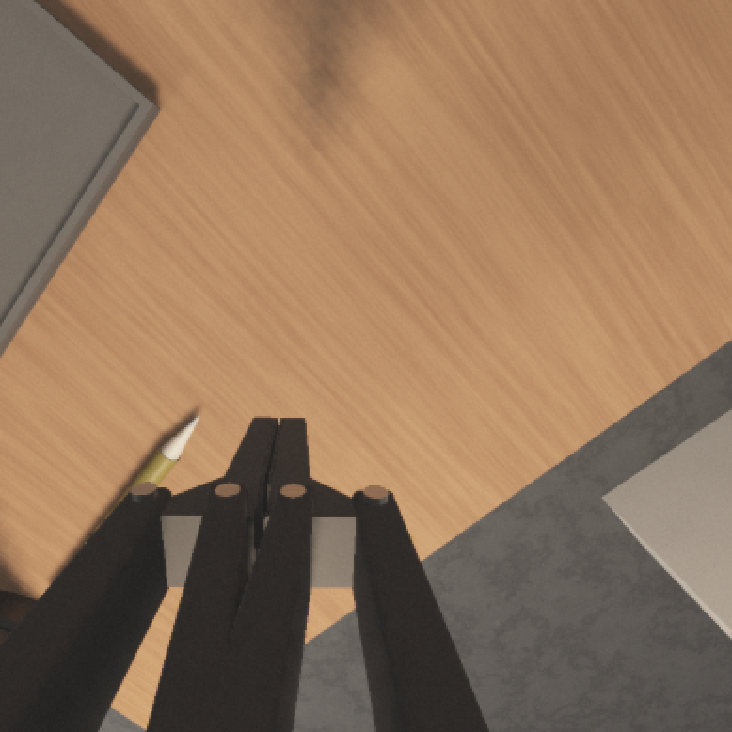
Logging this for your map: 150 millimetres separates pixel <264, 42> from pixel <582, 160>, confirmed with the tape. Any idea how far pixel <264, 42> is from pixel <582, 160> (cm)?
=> The stated value is 15 centimetres.
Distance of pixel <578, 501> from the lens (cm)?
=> That's 141.2 centimetres.
